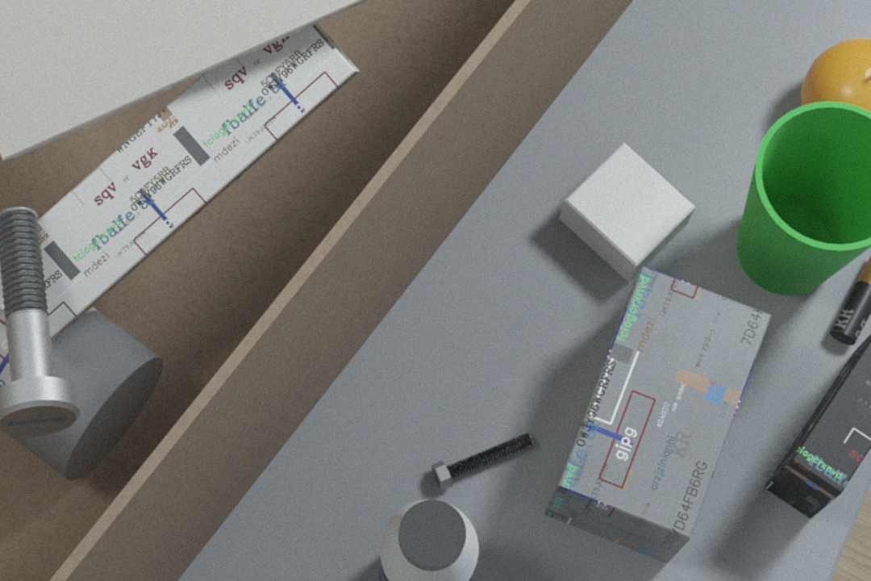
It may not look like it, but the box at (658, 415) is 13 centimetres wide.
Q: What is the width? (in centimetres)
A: 13 centimetres
